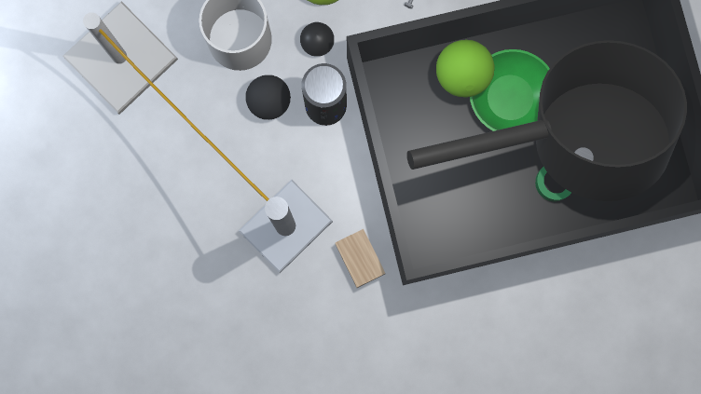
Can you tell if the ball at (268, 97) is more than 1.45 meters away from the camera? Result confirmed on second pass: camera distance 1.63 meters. yes
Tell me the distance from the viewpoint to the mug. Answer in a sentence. That's 1.7 meters.
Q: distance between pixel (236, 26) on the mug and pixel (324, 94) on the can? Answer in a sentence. I get 0.21 meters.
